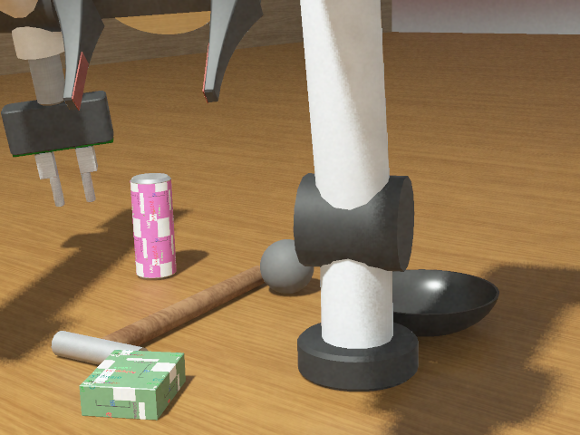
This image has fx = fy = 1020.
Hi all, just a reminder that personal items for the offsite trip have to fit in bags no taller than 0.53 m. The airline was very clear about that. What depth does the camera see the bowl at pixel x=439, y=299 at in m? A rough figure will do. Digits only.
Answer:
1.19
